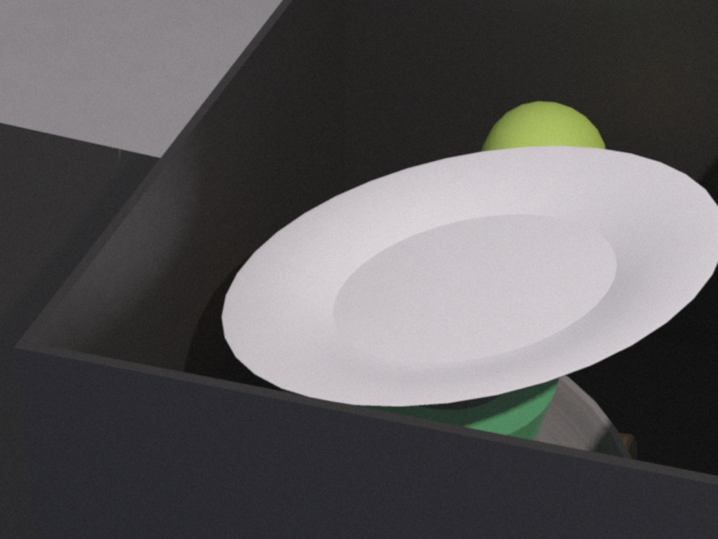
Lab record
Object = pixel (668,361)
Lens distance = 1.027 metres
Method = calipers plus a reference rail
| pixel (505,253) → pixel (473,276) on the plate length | 0.021 metres. |
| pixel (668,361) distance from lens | 1.027 metres. |
